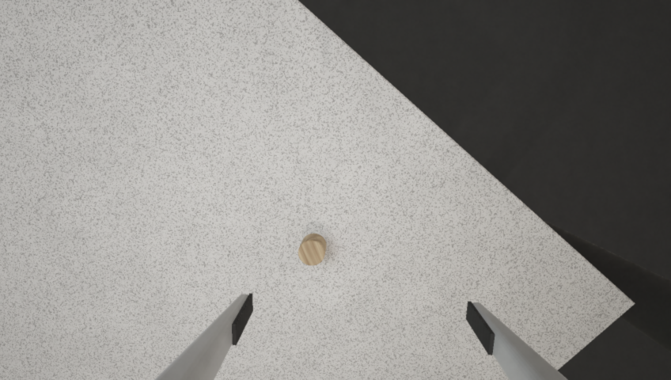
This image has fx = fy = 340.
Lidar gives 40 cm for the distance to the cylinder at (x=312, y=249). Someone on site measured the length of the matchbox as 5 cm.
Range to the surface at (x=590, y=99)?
124.7 cm
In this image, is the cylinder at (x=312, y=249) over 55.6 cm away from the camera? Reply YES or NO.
NO
